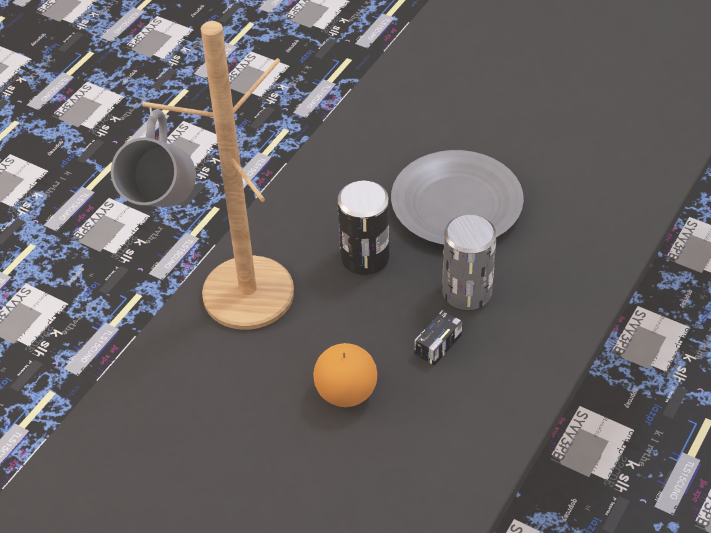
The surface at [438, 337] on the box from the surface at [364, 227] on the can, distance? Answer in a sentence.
That's roughly 17 cm.
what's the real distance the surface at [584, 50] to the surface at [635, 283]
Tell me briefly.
Just about 48 cm.
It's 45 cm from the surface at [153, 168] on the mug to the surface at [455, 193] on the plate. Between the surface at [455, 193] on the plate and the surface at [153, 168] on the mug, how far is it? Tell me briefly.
45 cm
